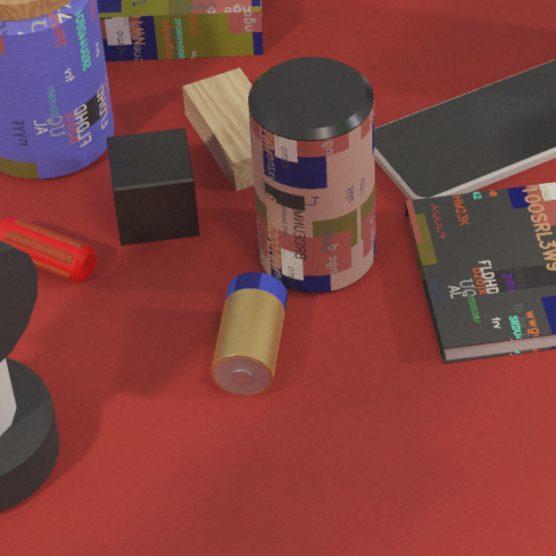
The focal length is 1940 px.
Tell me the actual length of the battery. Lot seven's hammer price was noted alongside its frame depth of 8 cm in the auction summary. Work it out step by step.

Depth ≈ 103.6 cm
Endpoints: (238, 394), (260, 273)
Size in pixels = √((260 − 238)² + (394 − 273)²) = 123 px
Physical size = depth × size in pixels ÷ focal length = 103.6 × 123 ÷ 1940 = 6.6 cm
